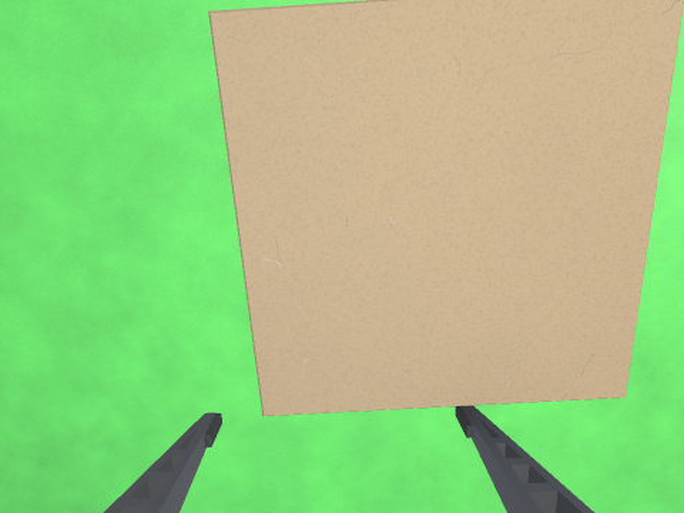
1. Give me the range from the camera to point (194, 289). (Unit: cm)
22.4
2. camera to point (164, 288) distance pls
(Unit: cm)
22.4
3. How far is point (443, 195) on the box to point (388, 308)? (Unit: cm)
4.2
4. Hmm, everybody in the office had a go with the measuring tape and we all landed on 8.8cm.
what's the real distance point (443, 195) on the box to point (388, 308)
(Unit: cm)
8.8
